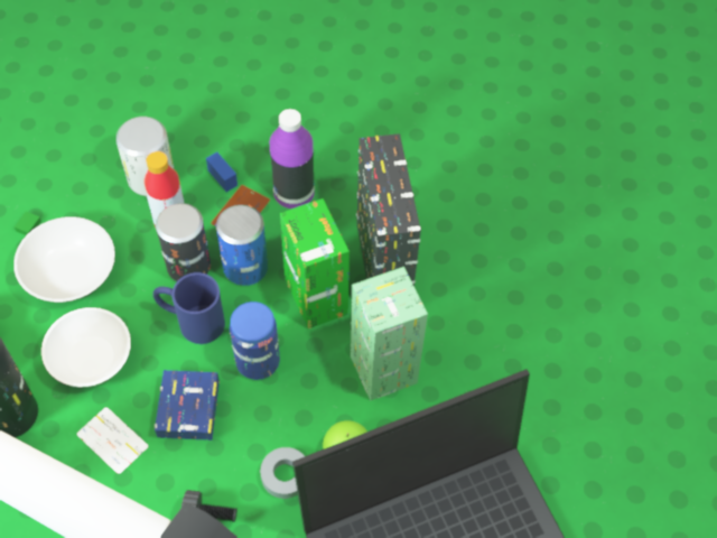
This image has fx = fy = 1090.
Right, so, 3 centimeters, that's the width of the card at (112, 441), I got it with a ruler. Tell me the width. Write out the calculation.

Actual span: about 3.0 cm (given)
Answer: 3.0 cm
